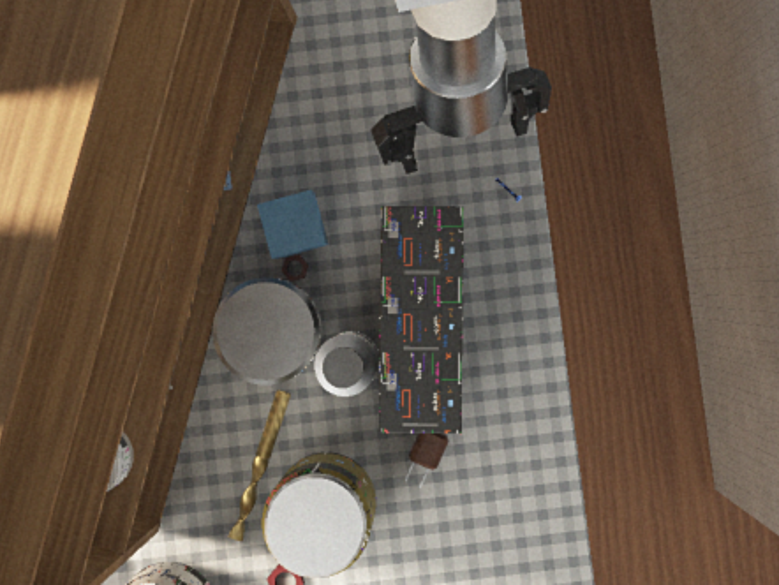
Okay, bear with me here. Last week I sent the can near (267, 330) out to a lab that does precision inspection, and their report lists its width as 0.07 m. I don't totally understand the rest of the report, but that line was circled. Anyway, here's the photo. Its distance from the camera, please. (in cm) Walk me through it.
Physical span = 7.0 cm (given)
Edges: (214, 331), (319, 331)
Span in the image = 319 − 214 = 105 px
Focal length ≈ 1800 px
Distance from the camera = focal length × physical span / span in the image = 1800 × 7.0 / 105 = 120.0 cm
